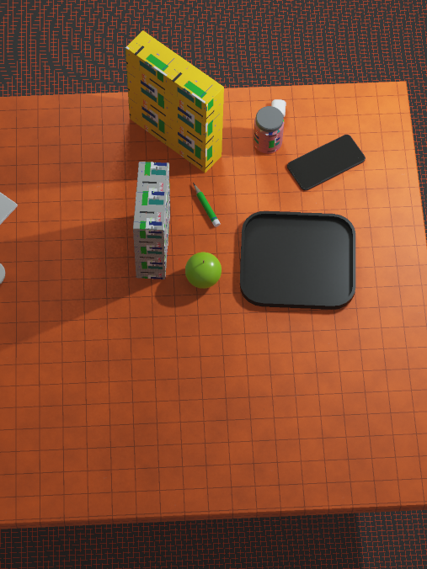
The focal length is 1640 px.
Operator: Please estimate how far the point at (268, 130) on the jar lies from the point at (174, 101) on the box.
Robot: 0.7 feet
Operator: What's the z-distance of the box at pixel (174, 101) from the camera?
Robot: 10.7 feet
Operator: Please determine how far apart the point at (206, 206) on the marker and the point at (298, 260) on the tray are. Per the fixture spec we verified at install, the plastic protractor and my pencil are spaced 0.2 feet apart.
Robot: 0.7 feet
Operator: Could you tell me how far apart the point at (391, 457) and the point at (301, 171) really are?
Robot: 2.1 feet
